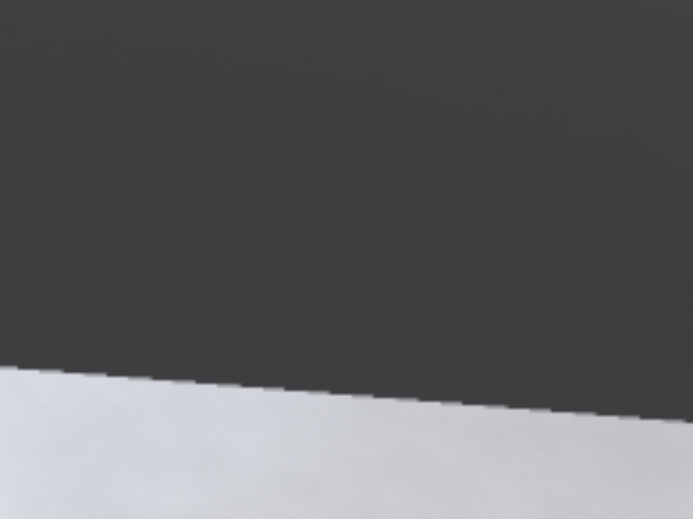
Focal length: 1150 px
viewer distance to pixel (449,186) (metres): 2.83
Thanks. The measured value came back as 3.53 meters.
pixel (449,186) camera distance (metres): 3.53
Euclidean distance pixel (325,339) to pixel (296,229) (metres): 0.48
